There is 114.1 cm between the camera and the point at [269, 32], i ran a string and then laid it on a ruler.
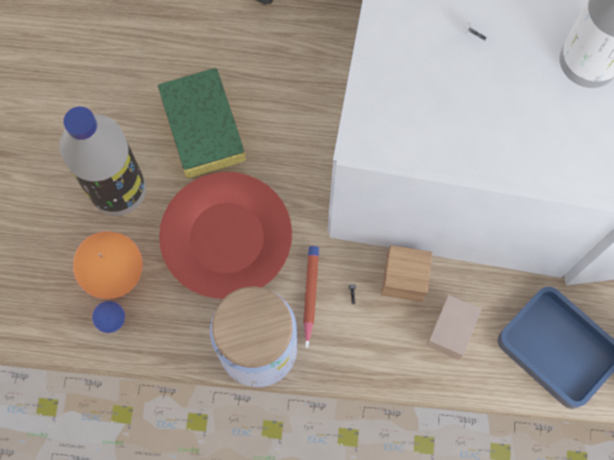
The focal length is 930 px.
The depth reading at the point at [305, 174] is 108.6 cm.
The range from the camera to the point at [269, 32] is 114.1 cm.
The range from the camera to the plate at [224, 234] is 106 cm.
